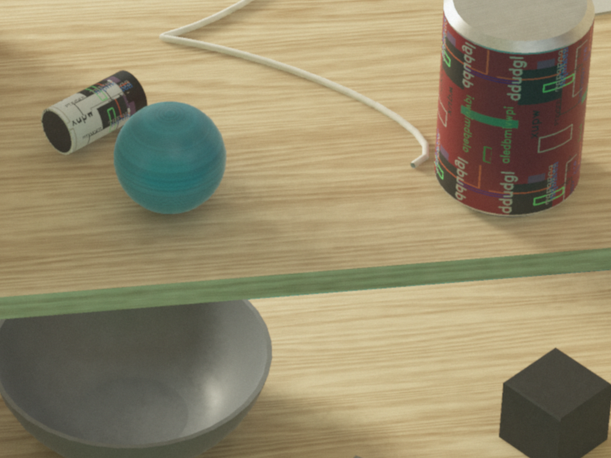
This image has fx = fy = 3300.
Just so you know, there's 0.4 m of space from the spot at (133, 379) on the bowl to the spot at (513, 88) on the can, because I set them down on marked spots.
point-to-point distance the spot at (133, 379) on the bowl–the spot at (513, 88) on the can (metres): 0.4
